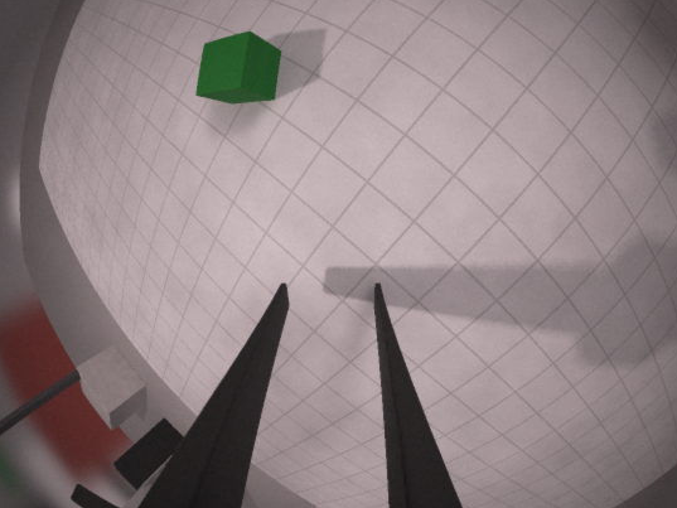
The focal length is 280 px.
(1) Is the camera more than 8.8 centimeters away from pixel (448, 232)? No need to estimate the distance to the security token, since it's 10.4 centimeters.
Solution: yep
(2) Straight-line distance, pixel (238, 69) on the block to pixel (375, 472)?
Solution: approximately 27.4 centimeters
